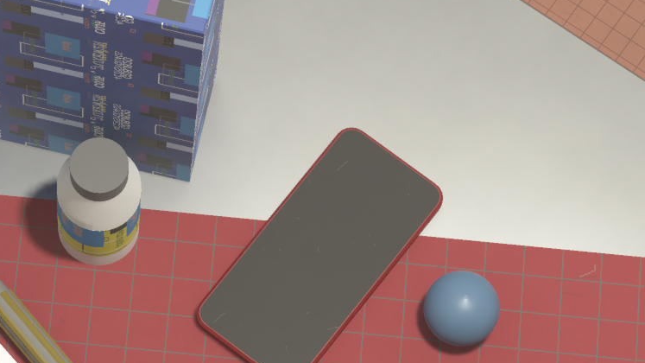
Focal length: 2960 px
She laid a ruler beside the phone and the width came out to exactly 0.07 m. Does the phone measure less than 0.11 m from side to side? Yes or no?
Yes

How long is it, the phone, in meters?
0.14 m

